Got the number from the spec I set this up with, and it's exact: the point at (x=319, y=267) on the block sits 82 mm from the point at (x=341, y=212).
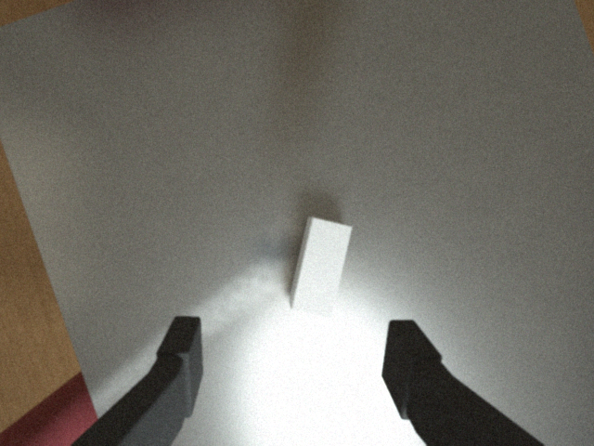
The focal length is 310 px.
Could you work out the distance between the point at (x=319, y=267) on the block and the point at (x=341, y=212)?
82 mm
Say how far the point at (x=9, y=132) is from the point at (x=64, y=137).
68 mm
